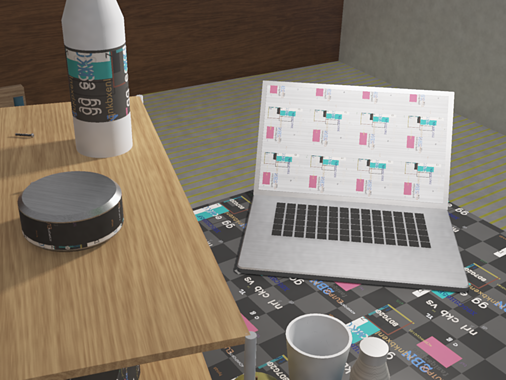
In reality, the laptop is 0.355 m wide.
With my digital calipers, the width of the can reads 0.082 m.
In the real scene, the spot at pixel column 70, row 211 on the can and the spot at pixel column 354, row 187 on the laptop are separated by 0.76 m, point to point.
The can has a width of 0.082 m.
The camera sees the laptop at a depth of 1.207 m.
